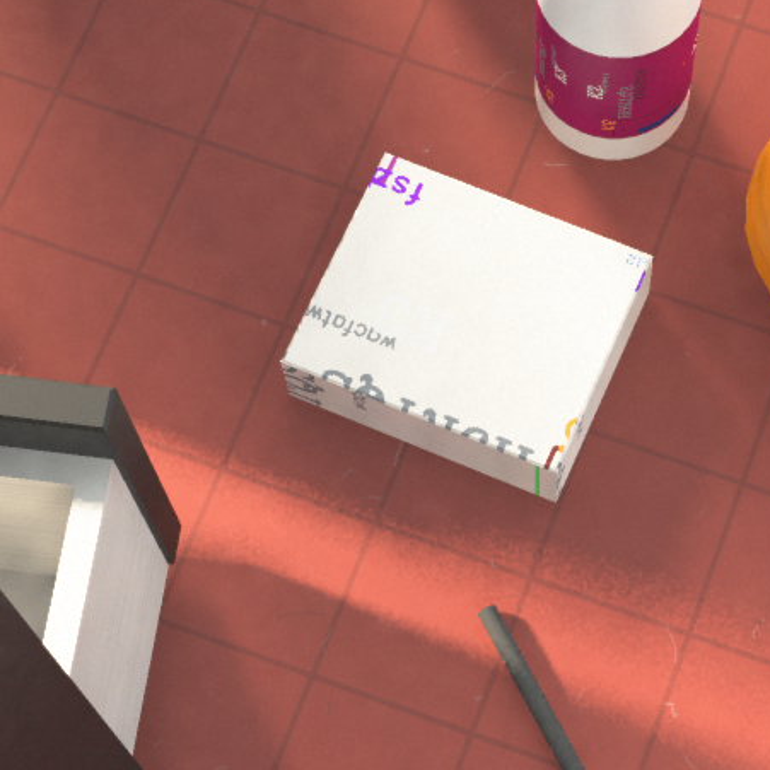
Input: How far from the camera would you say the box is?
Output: 694 millimetres
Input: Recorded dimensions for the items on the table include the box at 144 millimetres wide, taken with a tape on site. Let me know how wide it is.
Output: 144 millimetres
